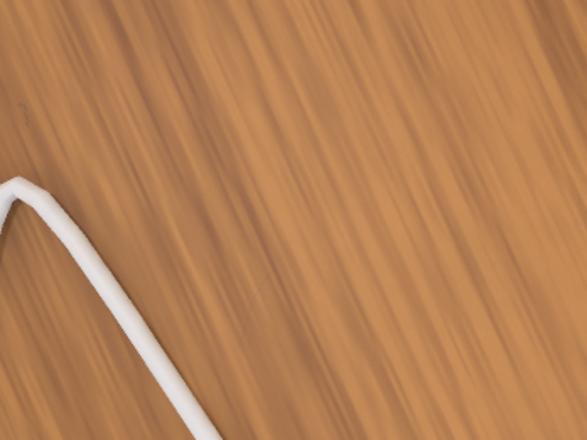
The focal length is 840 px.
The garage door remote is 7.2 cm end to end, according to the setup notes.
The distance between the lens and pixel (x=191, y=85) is 26 cm.
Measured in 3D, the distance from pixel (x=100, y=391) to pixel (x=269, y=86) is 11 cm.
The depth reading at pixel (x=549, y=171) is 24 cm.
